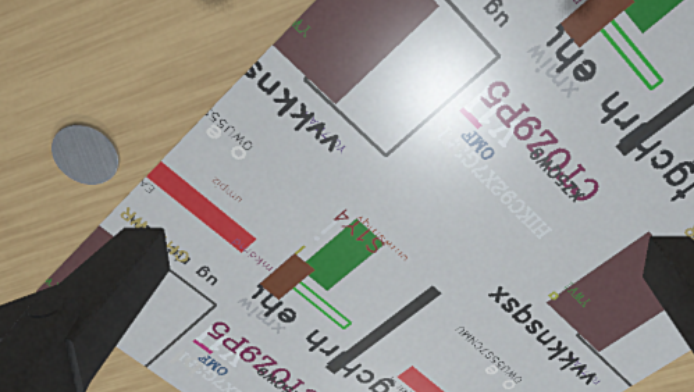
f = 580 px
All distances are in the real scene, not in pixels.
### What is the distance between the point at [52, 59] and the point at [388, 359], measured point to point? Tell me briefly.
Straight line: 7 inches.

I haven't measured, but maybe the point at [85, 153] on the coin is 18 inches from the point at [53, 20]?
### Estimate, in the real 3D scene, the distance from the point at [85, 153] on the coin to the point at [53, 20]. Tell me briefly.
My estimate is 1.9 inches.

